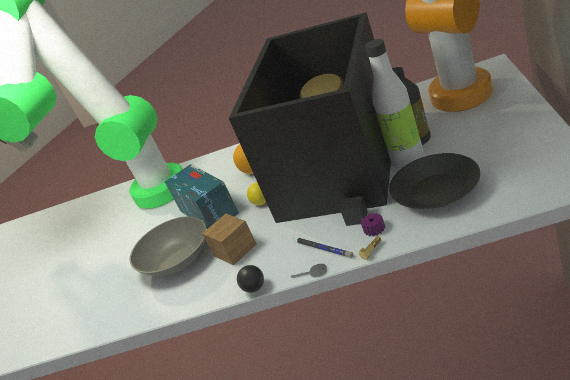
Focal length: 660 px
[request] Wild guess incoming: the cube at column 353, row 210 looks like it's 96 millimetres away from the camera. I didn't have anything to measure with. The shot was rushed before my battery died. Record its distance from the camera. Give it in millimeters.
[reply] The cube at column 353, row 210 is at a depth of 1061 millimetres.
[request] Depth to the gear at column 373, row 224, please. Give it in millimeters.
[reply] The depth at the gear at column 373, row 224 is 1032 millimetres.
